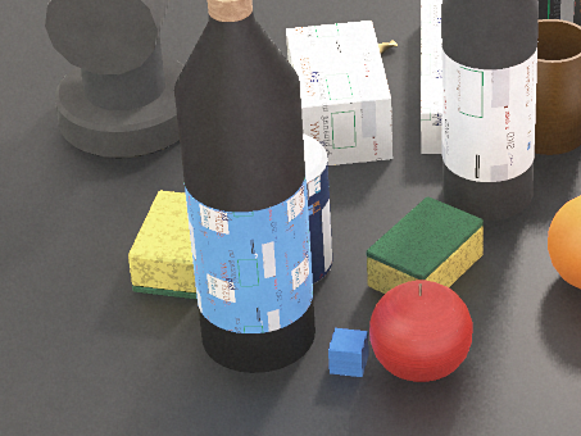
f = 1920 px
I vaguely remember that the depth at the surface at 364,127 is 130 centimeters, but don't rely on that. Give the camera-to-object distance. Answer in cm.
163 centimeters
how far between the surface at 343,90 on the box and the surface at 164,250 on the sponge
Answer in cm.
23 centimeters
